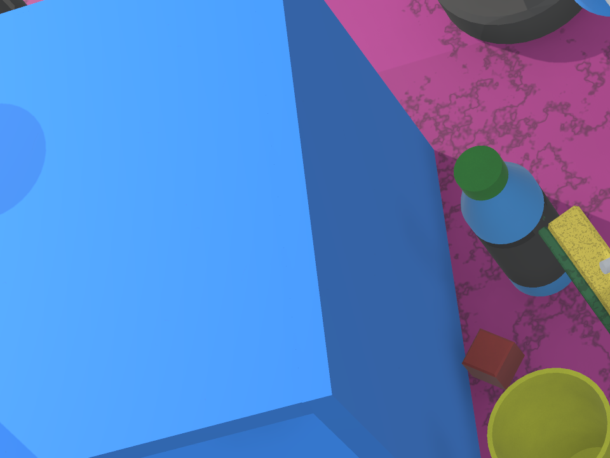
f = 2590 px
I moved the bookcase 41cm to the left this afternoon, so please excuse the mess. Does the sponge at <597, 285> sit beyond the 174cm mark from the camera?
nope

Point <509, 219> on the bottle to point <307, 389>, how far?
26cm

